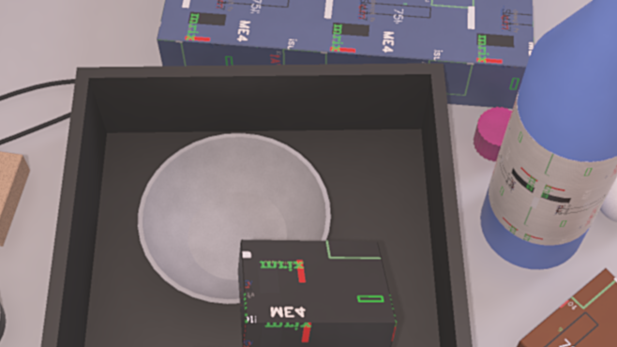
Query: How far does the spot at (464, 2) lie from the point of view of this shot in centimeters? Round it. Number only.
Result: 75
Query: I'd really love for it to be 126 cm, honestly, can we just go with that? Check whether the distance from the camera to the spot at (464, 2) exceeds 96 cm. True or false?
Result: False
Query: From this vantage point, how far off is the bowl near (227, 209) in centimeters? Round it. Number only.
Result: 72
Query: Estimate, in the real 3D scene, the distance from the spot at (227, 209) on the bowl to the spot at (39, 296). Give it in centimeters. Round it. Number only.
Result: 14
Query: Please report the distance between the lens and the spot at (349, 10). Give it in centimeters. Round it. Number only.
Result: 75
